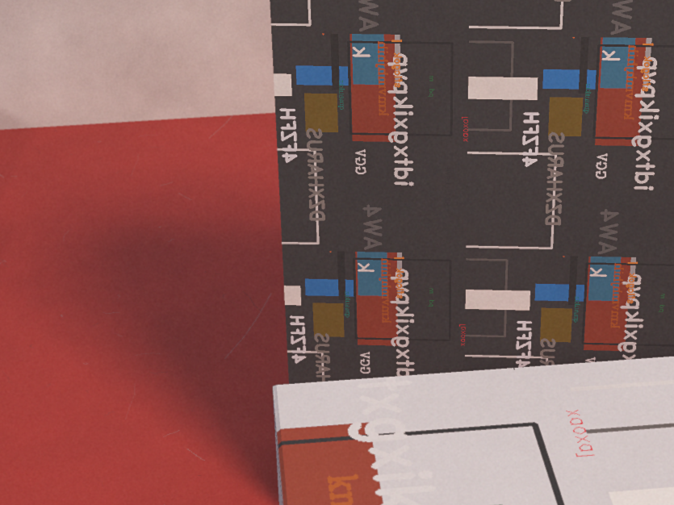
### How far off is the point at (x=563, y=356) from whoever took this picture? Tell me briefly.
Somewhere near 0.579 meters.

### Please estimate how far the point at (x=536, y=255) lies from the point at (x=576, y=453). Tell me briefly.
Roughly 0.242 meters.

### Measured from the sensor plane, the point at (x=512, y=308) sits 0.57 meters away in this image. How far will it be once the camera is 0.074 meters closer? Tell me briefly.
It works out to 0.496 meters.

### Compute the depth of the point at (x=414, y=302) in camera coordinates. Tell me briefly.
The depth is 0.572 meters.

